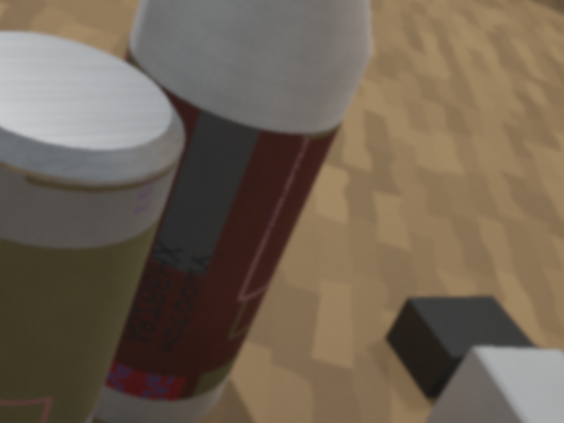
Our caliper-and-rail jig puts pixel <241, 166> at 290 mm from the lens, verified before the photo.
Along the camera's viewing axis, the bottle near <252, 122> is 280 mm out.
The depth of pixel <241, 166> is 290 mm.
